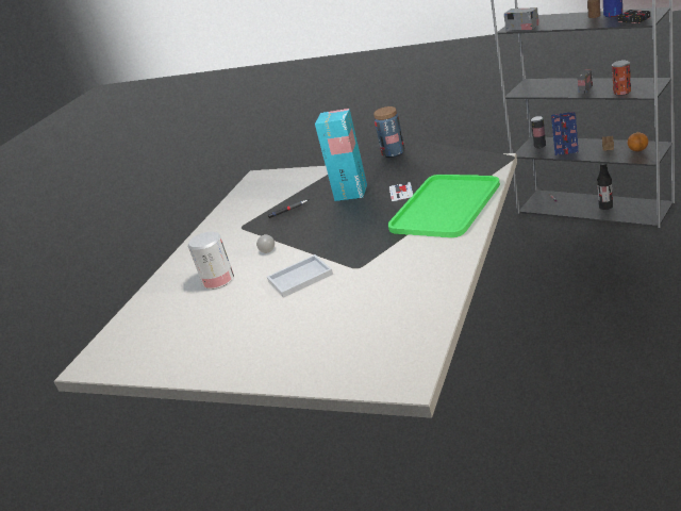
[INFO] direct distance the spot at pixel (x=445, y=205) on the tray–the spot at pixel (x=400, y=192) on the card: 0.16 meters
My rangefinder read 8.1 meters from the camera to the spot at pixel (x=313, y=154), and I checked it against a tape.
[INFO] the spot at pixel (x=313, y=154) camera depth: 8.1 meters
